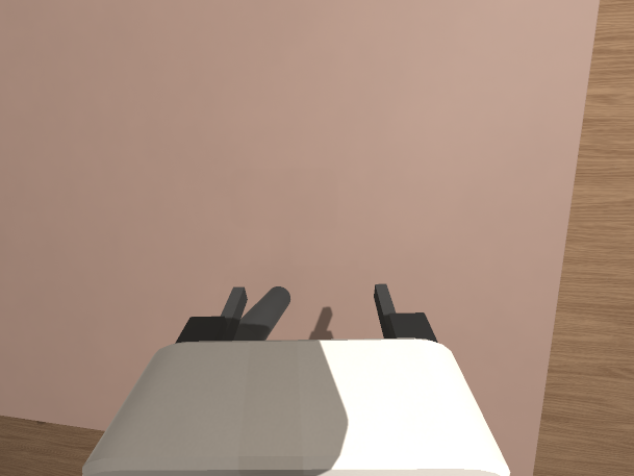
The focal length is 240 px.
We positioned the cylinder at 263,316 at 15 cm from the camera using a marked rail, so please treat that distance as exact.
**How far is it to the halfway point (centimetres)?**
7.5

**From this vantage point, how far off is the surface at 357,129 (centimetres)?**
18

